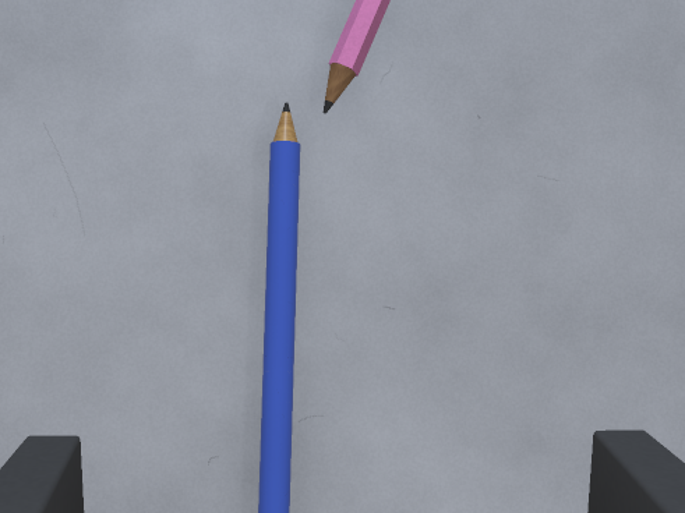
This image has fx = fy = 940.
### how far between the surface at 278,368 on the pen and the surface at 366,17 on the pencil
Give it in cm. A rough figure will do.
10

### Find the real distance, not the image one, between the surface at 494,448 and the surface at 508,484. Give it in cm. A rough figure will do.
1

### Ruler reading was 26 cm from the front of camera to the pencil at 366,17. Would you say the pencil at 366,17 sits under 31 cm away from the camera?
yes

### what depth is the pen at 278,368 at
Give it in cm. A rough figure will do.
25

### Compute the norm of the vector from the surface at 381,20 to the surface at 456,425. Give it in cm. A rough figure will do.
11

